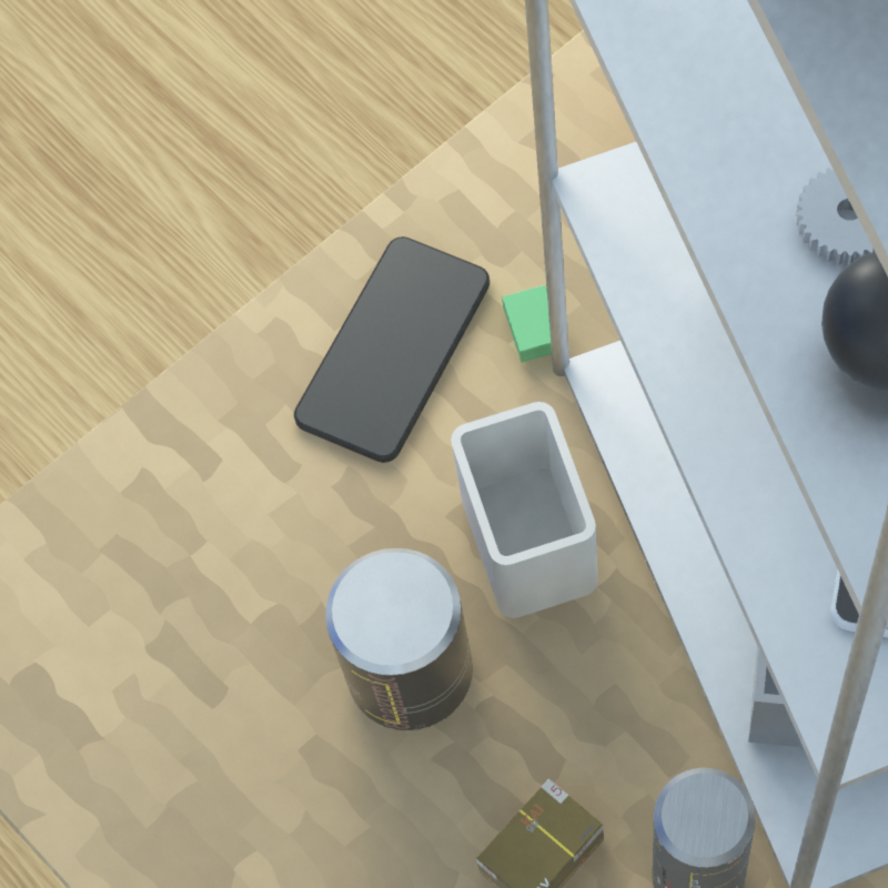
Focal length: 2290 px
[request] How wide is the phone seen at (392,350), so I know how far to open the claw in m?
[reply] 0.07 meters
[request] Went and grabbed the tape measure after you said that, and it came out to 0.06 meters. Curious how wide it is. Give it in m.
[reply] 0.06 meters
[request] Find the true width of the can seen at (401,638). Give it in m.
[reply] 0.06 meters
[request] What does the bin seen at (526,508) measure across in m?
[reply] 0.06 meters
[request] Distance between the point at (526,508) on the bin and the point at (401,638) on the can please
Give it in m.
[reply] 0.15 meters
